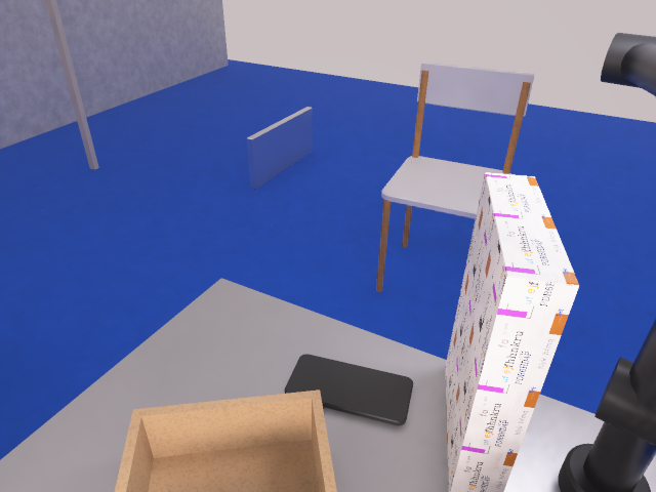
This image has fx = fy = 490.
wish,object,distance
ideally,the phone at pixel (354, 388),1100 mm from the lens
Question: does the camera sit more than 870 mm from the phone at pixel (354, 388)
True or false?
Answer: False

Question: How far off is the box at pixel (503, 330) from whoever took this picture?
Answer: Approx. 392 mm

